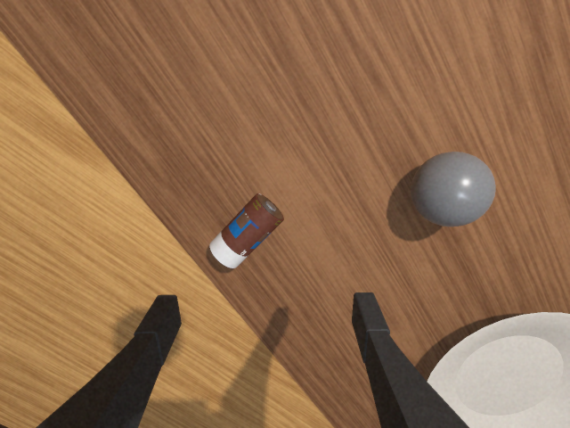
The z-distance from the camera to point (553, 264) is 10 in.
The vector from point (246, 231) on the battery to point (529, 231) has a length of 8 in.
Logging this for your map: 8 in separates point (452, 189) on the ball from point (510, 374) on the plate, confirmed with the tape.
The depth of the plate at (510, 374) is 10 in.
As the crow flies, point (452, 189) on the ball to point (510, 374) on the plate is 8 in.
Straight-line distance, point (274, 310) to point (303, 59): 7 in.
